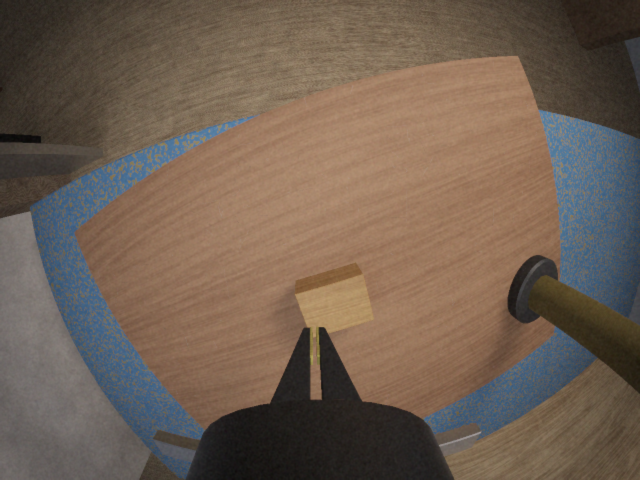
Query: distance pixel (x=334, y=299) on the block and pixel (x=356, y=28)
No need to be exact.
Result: 121 cm
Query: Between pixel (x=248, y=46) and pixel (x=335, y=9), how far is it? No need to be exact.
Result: 44 cm
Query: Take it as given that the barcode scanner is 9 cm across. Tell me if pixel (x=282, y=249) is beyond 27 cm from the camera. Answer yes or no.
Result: no
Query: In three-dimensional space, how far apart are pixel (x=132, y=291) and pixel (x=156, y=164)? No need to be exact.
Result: 14 cm
